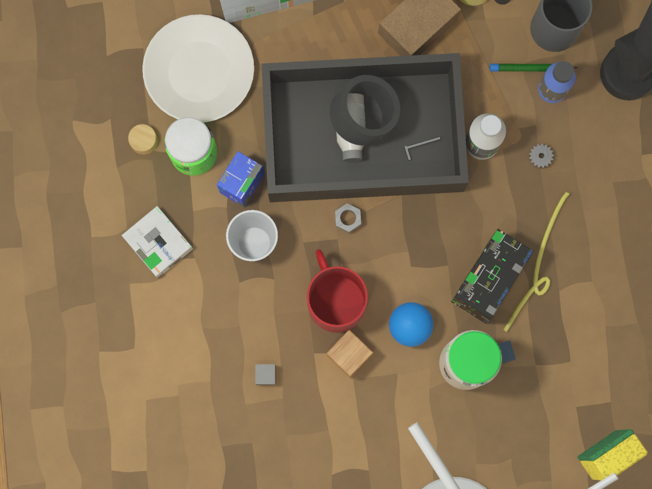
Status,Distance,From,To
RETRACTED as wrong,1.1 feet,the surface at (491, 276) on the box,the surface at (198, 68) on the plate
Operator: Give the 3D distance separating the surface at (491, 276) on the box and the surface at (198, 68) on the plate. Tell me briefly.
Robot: Somewhere around 1.8 feet.
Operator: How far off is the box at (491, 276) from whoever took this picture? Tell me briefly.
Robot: I'd estimate 6.8 feet.
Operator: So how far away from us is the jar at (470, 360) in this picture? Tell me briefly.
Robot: It's roughly 6.5 feet from the lens.
